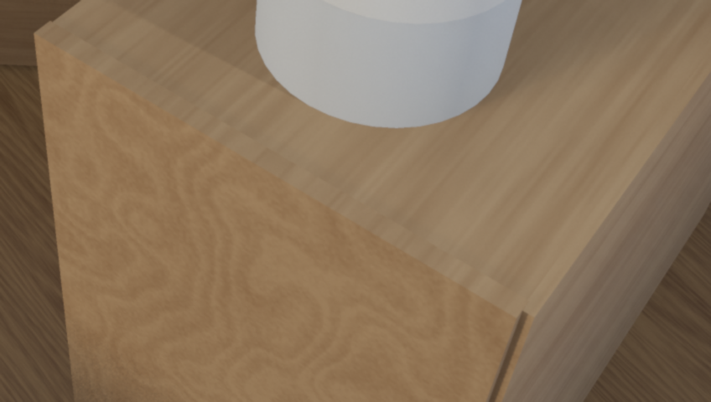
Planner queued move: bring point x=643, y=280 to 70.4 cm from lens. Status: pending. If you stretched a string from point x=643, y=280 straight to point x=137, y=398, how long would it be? 25.2 cm
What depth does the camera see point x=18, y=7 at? 75.1 cm
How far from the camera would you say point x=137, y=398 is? 49 cm
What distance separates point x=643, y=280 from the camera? 60.7 cm
